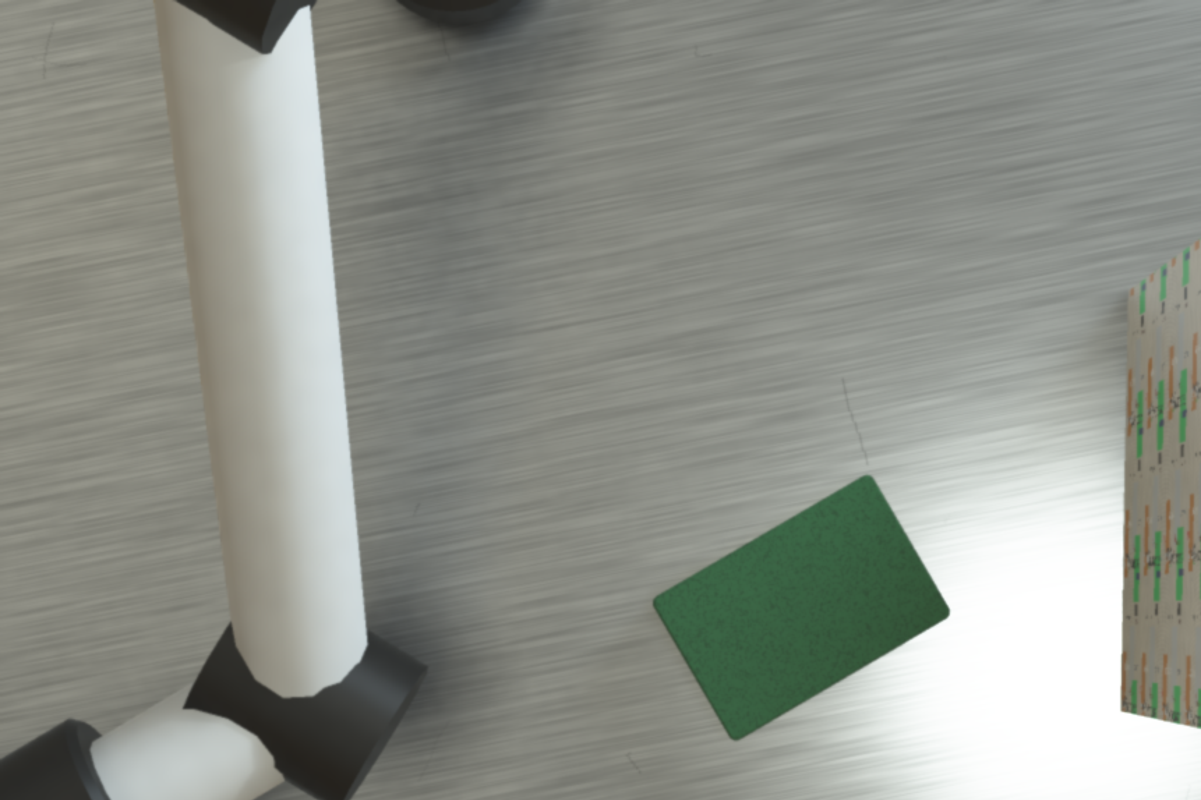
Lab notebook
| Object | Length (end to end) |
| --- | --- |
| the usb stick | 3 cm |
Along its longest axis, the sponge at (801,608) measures 9 cm.
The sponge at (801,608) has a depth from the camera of 126 cm.
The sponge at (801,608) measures 6 cm across.
